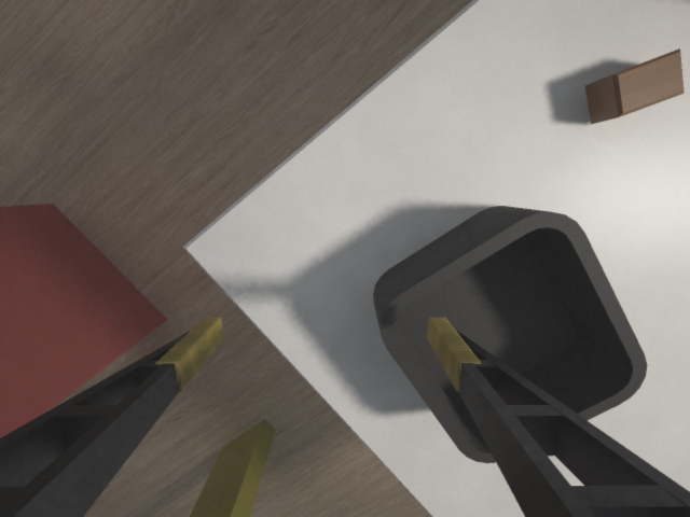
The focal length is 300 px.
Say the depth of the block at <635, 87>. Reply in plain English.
That's 0.121 metres.
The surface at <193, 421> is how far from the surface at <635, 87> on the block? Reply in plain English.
I'd say 1.486 metres.
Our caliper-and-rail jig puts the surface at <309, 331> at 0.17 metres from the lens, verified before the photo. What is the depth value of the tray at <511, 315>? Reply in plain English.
The camera is 0.163 metres from the tray at <511, 315>.
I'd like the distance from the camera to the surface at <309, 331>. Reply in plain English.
From what you told me, 0.17 metres.
